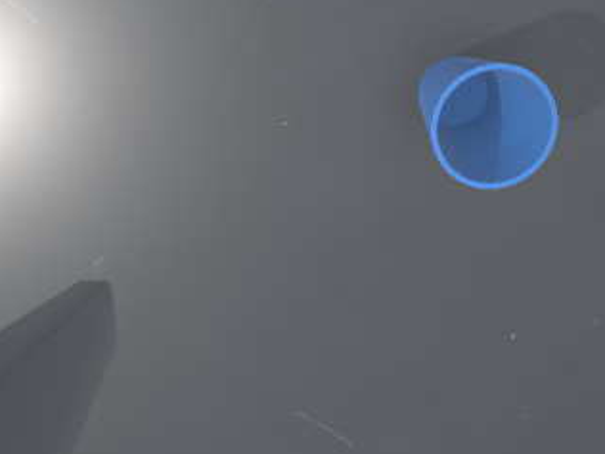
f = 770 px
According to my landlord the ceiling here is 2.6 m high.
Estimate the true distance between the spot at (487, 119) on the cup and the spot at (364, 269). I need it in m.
Around 0.128 meters, point to point.
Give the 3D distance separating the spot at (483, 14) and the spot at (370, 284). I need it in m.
Around 0.188 meters, point to point.
